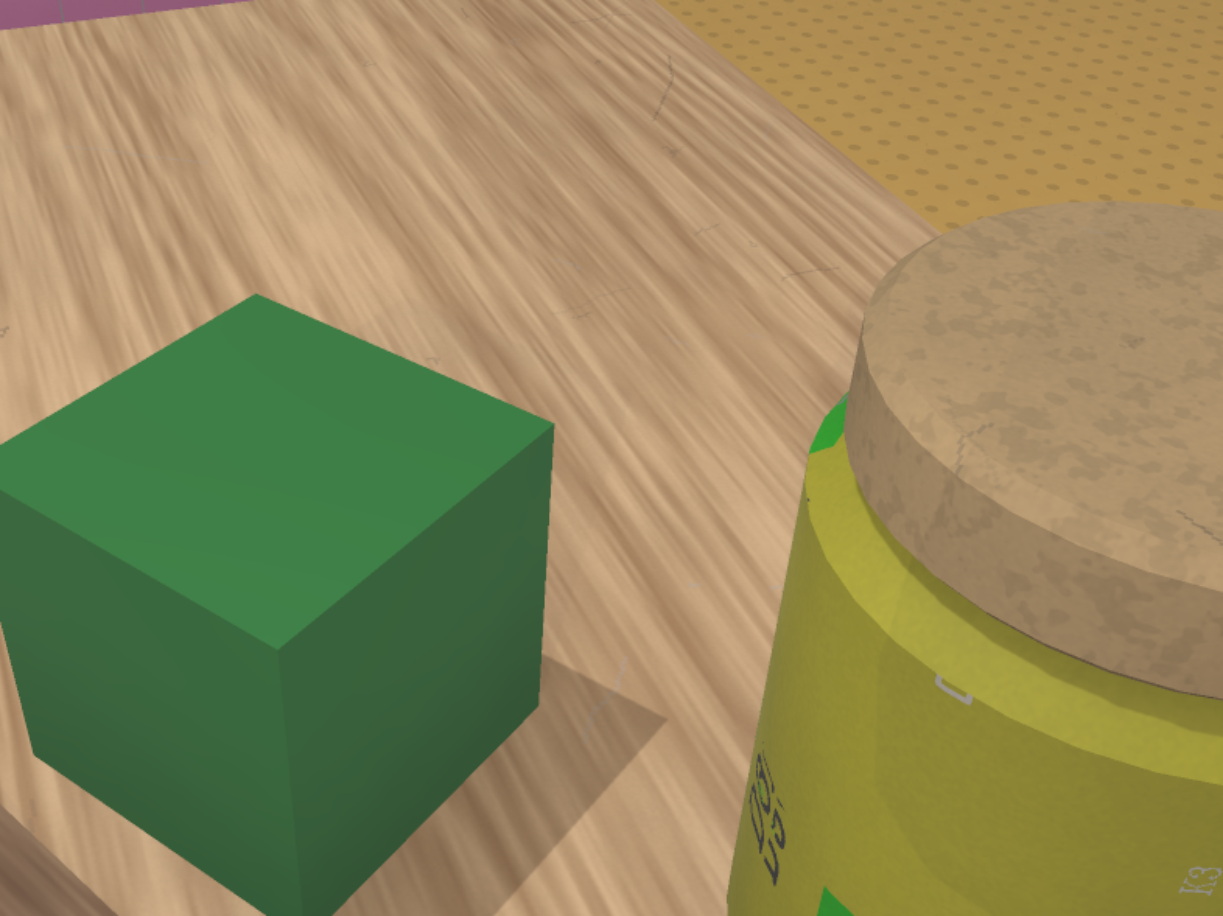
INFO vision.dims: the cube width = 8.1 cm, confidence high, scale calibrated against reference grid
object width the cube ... 8.1 cm.
